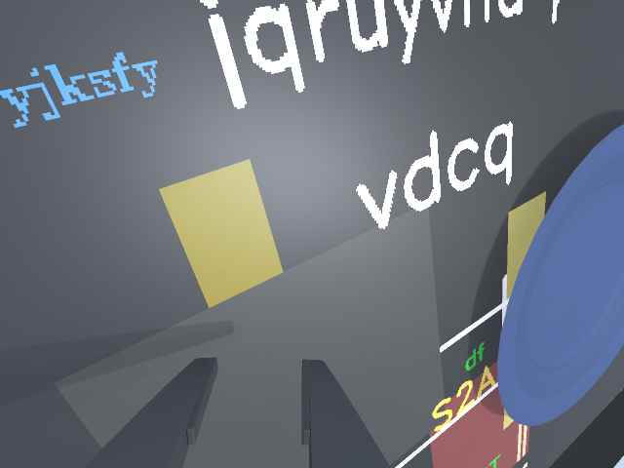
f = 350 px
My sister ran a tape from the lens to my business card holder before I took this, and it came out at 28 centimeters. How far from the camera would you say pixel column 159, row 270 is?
10.5 centimeters
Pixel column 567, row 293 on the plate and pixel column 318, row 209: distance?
21.2 centimeters
